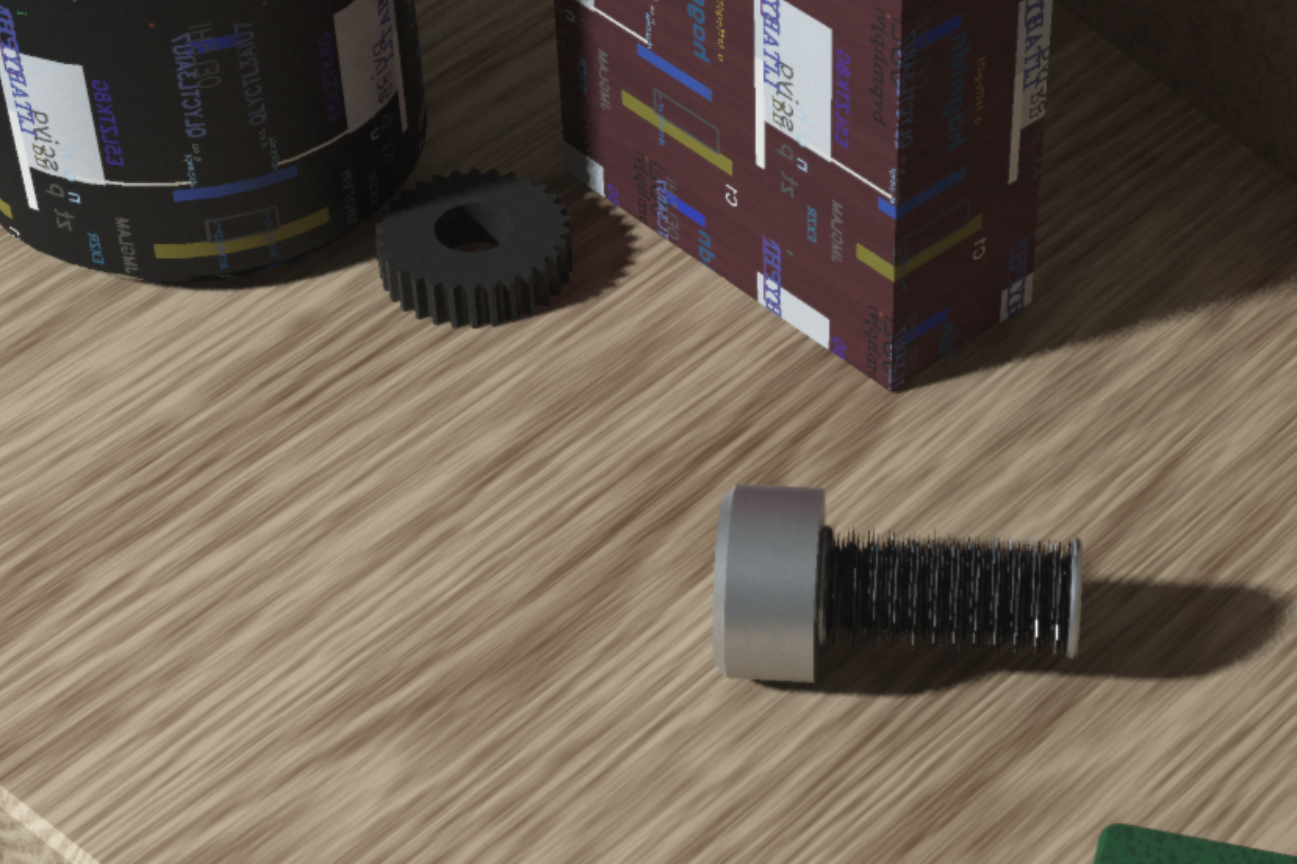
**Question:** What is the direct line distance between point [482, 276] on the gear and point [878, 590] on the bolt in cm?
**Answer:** 11.5 centimeters

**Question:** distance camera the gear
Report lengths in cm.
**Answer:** 55.4 centimeters

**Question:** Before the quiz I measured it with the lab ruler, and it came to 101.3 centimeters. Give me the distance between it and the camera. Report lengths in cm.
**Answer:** 101.3 centimeters

